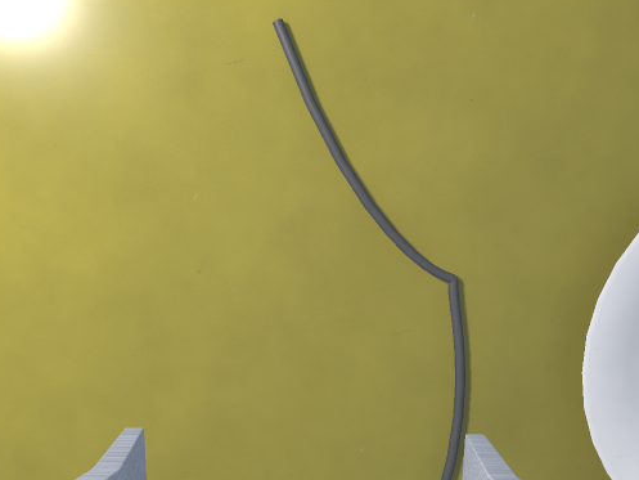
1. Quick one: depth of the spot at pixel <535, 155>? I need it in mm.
About 268mm.
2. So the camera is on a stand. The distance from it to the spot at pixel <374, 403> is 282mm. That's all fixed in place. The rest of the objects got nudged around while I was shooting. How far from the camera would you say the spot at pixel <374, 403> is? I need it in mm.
282mm.
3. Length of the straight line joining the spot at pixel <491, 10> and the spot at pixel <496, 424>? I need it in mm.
About 219mm.
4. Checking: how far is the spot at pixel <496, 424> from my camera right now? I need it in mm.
About 287mm.
